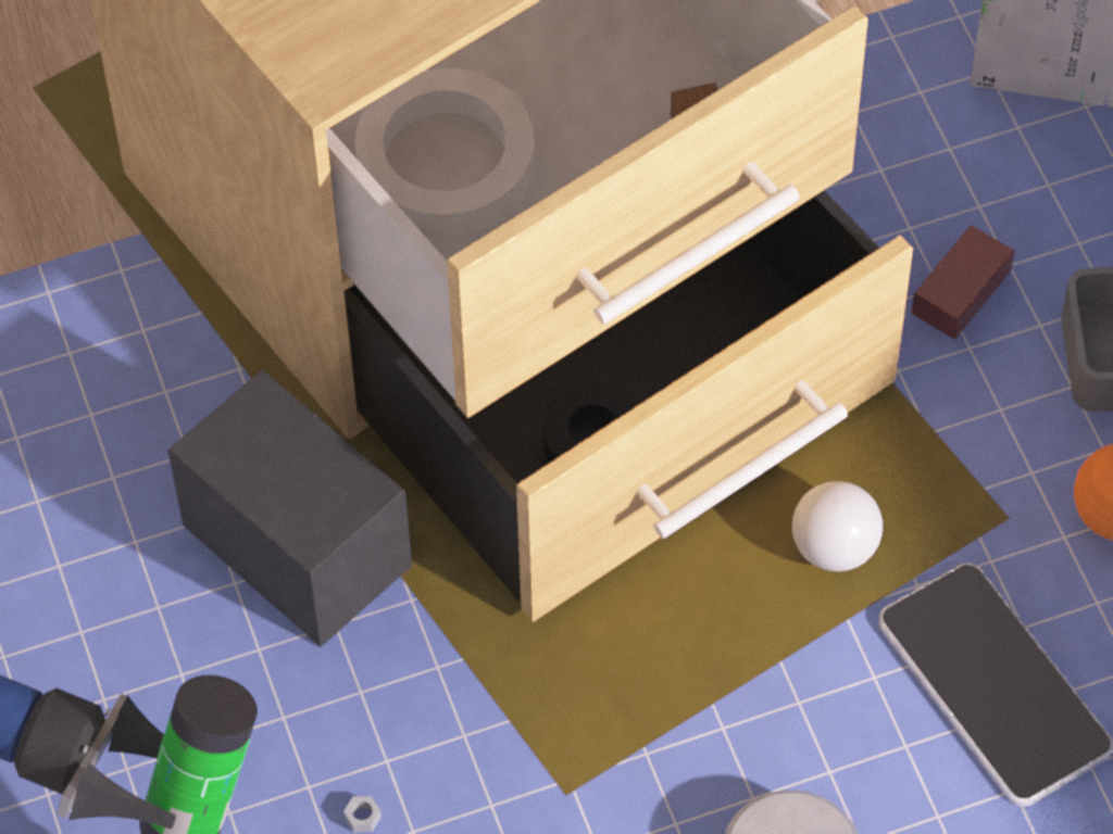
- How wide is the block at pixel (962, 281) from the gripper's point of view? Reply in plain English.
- It's about 4 cm across.
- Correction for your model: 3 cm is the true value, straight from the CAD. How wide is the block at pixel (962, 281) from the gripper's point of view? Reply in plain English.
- It's 3 cm.
